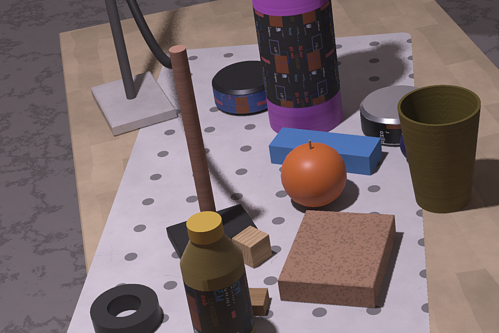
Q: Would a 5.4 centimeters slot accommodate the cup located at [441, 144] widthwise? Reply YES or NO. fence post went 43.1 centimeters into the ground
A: NO.
